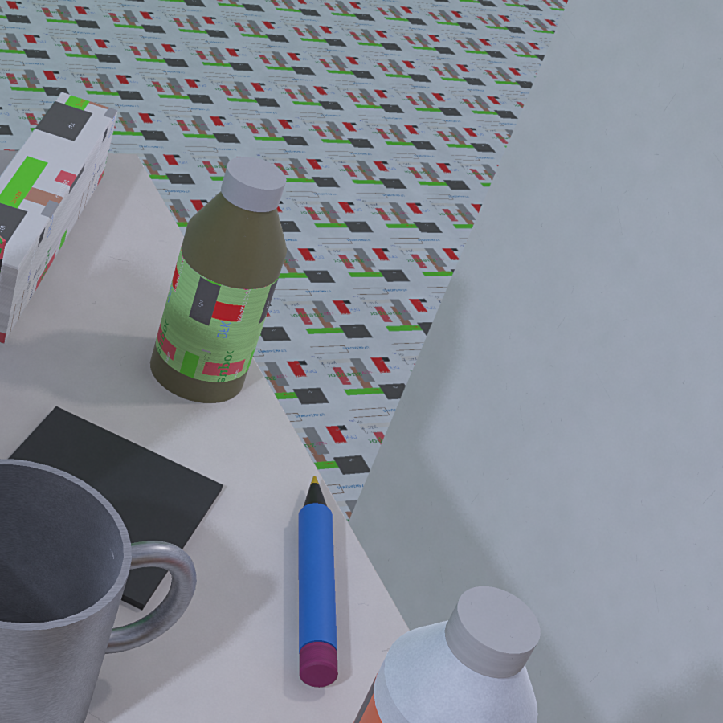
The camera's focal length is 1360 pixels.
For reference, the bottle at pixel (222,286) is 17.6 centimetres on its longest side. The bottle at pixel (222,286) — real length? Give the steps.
Real span = 17.6 cm (as stated)
Answer: 17.6 cm
